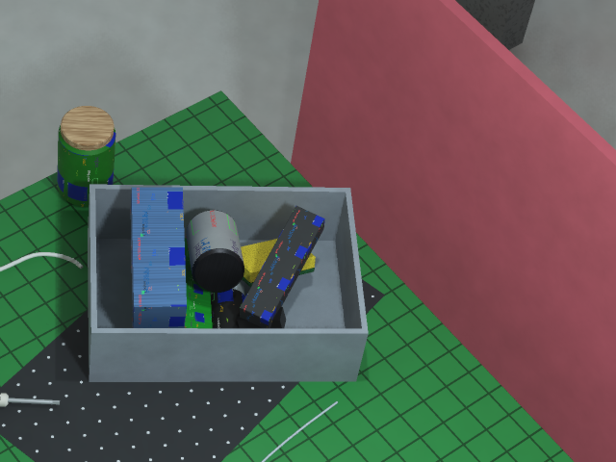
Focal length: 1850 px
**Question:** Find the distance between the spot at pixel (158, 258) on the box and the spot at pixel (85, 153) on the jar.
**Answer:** 0.23 meters

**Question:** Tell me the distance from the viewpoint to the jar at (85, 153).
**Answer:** 2.68 meters

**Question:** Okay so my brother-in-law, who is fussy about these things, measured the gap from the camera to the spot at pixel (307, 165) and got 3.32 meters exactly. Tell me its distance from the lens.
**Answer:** 3.32 meters

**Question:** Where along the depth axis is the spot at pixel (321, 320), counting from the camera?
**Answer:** 2.75 meters

